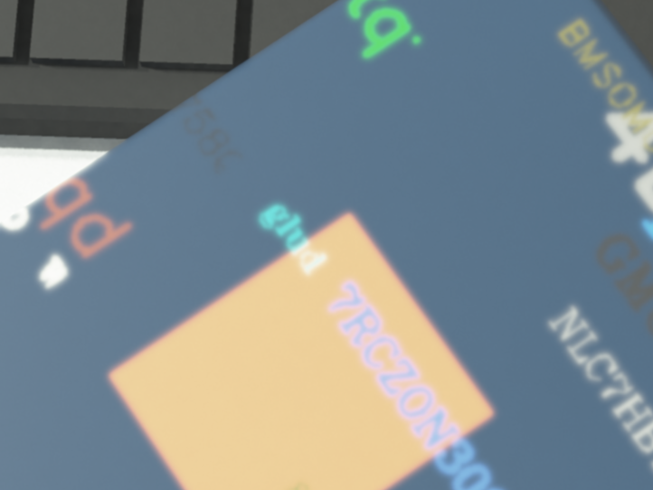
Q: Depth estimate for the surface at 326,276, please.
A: 0.177 metres
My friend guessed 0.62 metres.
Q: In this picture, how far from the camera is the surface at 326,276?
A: 0.177 metres
